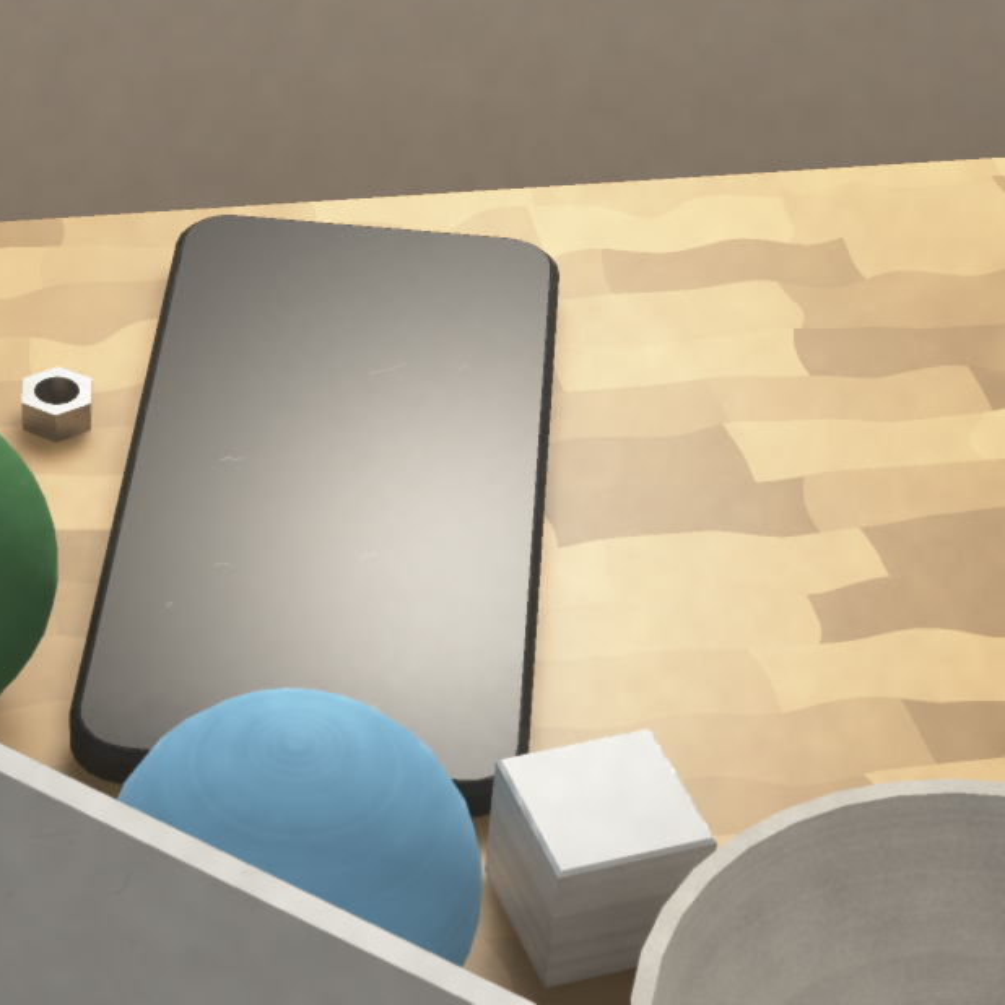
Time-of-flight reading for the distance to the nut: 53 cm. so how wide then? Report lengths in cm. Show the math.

Depth ≈ 53.0 cm (given)
Endpoints: (21, 404), (90, 404)
Span in the image = 90 − 21 = 69 px
Focal length ≈ 3170 px
Real span = depth × span in the image ÷ focal length = 53.0 × 69 ÷ 3170 = 1.2 cm
